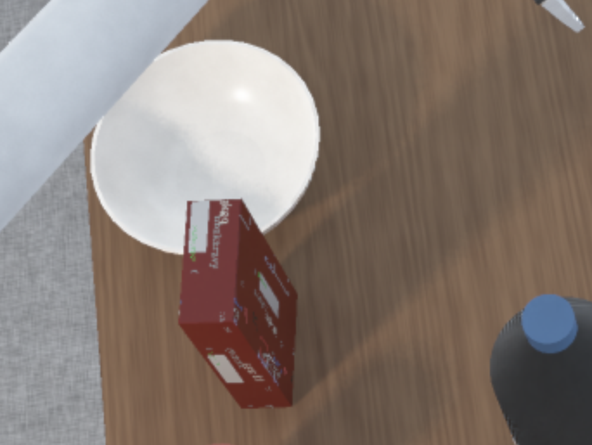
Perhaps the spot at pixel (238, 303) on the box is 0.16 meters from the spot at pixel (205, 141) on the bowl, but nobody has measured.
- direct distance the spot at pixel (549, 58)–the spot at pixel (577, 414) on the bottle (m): 0.44
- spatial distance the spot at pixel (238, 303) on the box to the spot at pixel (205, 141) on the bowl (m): 0.27
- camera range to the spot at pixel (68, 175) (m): 2.73
